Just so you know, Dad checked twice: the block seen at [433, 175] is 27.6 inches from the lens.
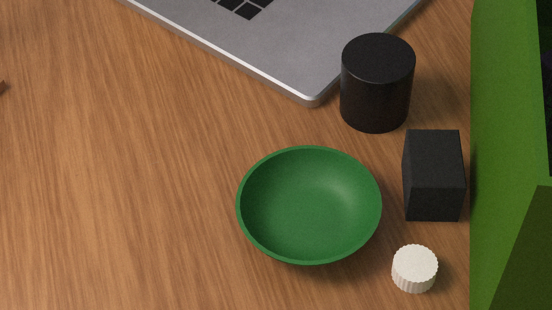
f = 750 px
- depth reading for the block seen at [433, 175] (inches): 27.6
